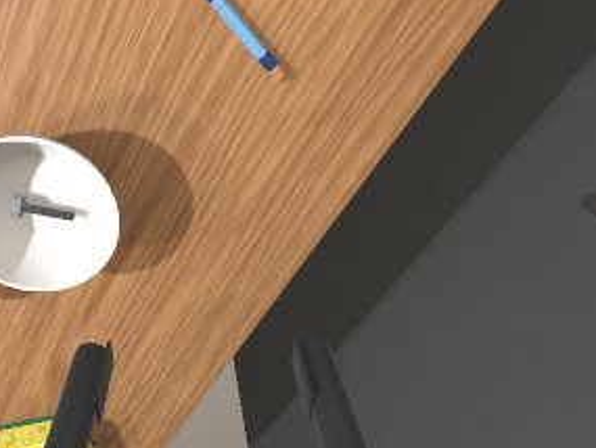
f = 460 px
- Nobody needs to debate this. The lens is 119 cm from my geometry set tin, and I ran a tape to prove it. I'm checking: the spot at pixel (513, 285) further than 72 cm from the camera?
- no
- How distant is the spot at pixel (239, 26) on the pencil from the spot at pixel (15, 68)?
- 17 cm
